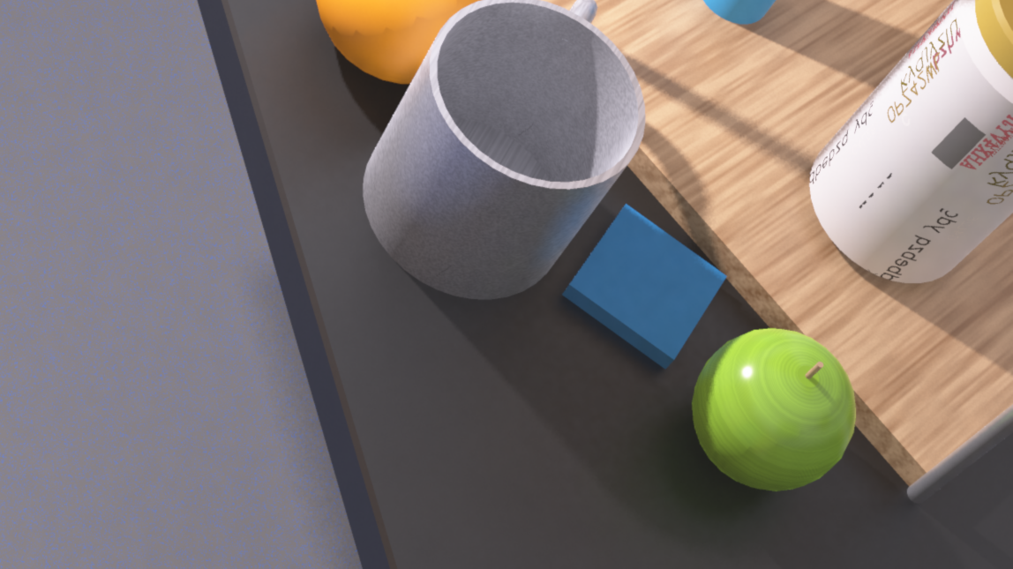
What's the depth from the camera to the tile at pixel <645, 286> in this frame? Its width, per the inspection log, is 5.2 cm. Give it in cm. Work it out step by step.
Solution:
Physical size: about 5.2 cm, as given
Edge pixels: (593, 249), (696, 322)
Size in pixels = sqrt((696 - 593)^2 + (322 - 249)^2) = 126 px
Focal length: about 2050 px
Distance = focal length * physical size / size in pixels = 2050 * 5.2 / 126 = 84.6 cm
